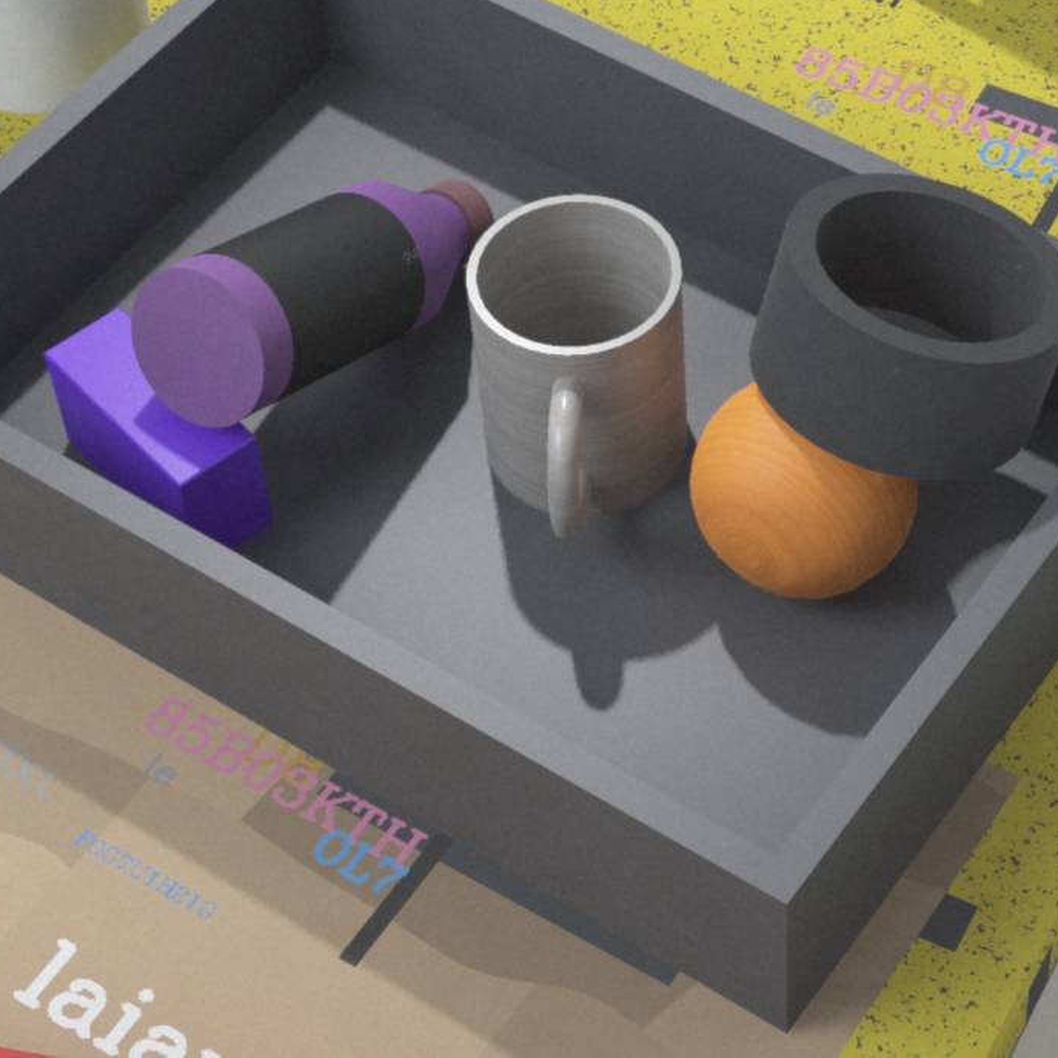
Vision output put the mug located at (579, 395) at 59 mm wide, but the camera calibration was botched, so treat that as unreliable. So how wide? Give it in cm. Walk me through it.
Distance from the camera ≈ 102.5 cm
Endpoints: (478, 379), (684, 354)
Span in pixels = √((684 - 478)² + (379 - 354)²) = 208 px
Focal length ≈ 3160 px
Real span = distance from the camera · span in pixels / focal length = 102.5 · 208 / 3160 = 6.7 cm
